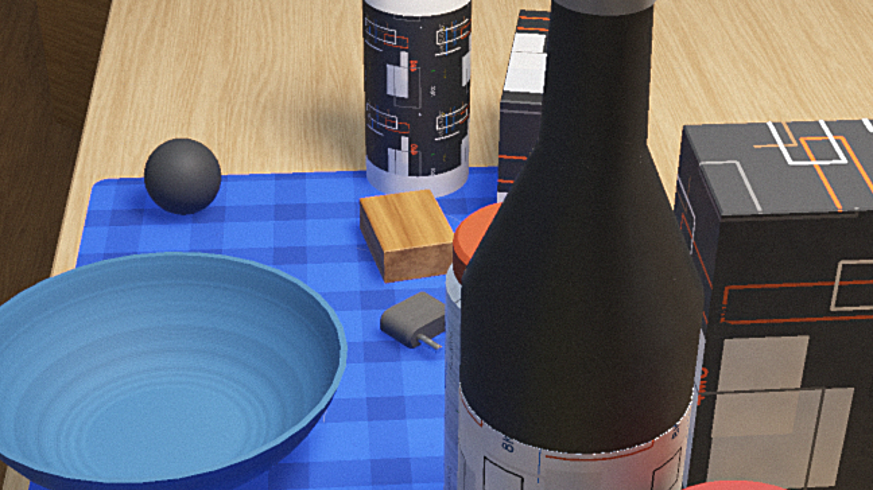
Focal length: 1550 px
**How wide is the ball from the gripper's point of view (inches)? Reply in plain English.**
Around 1.6 inches, I'd say.

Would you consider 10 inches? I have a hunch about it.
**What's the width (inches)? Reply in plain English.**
It measures about 1.6 inches.

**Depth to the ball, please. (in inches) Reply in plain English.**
Looks like 33.3 inches.

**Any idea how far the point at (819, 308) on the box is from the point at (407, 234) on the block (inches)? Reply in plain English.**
Somewhere around 11.9 inches.

